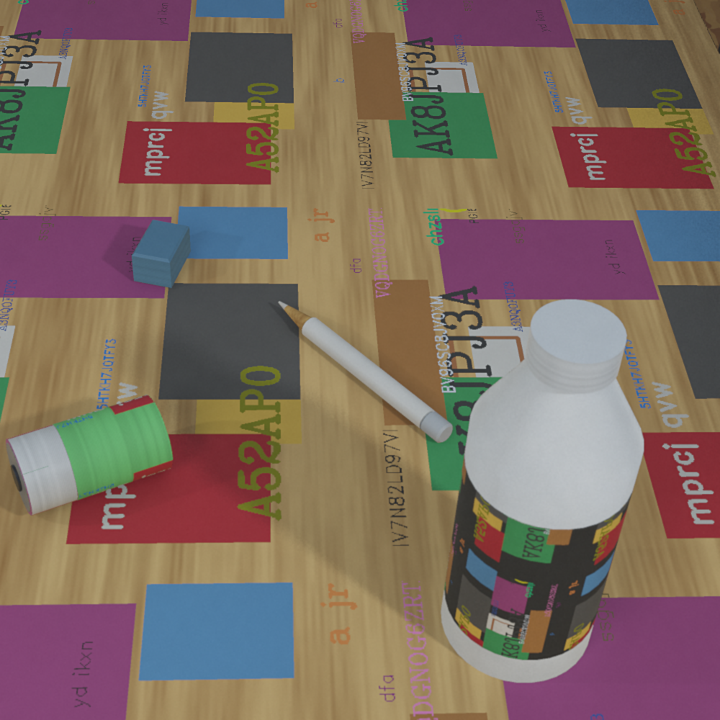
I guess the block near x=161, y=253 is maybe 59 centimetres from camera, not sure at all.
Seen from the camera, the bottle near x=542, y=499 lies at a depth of 41.8 centimetres.
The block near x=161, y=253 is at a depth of 63.5 centimetres.
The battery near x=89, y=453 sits 52.4 centimetres from the camera.
